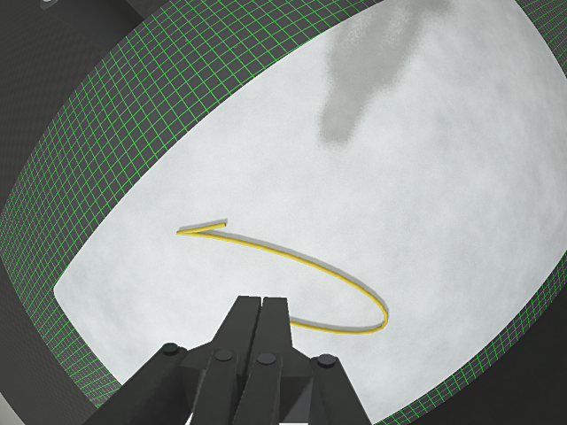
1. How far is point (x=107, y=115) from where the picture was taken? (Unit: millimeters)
Estimated at 188 millimeters.
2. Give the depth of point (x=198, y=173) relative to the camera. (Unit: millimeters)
Around 188 millimeters.
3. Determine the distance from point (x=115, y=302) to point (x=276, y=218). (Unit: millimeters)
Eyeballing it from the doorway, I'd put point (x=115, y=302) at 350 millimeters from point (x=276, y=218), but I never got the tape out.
They're about 176 millimeters apart.
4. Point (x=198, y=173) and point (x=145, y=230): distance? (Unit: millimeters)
They're about 66 millimeters apart.
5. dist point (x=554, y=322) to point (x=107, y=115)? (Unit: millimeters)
837 millimeters
